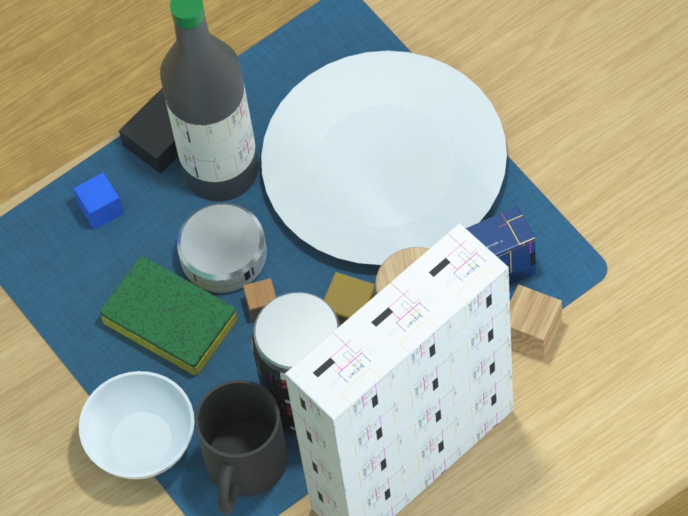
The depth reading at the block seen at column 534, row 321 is 2.74 m.
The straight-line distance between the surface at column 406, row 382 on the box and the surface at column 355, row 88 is 0.5 m.
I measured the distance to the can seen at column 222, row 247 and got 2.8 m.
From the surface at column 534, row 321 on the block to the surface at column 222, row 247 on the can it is 0.31 m.
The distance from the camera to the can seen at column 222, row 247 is 2.8 m.
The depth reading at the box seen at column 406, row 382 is 2.49 m.
